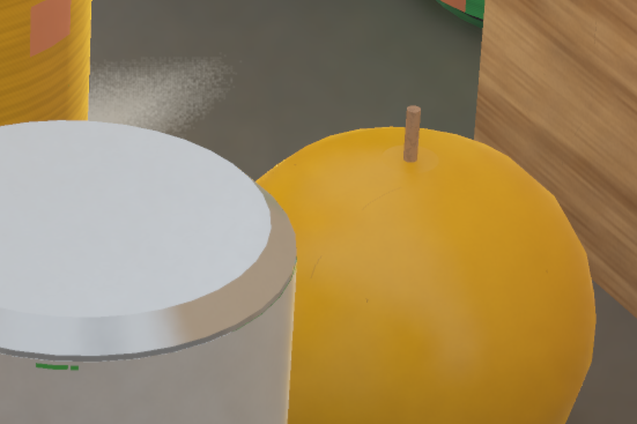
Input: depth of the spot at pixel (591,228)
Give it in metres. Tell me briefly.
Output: Close to 0.908 metres.
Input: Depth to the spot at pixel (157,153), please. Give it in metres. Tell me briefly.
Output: Maybe 0.699 metres.
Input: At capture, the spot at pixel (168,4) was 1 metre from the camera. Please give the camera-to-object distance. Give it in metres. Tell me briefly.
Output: Based on your figure, 1 metre.
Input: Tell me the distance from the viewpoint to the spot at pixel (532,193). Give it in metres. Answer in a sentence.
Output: It's 0.816 metres away.
